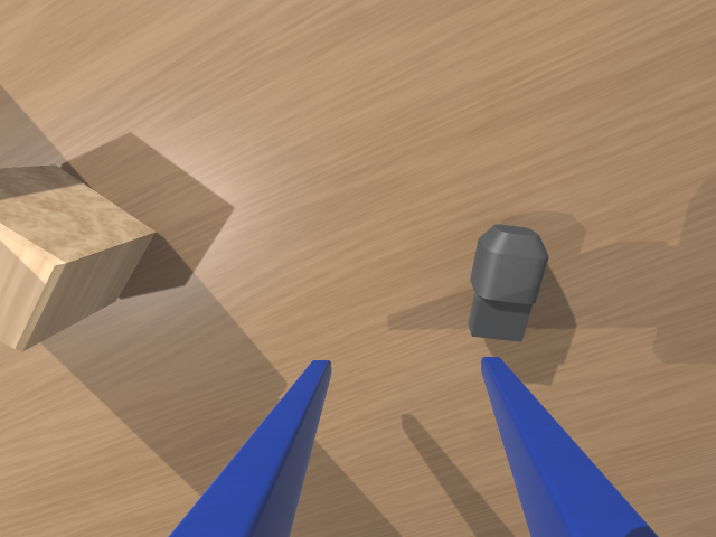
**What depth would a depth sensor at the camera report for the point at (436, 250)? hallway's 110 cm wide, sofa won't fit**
It's 12.2 cm away.

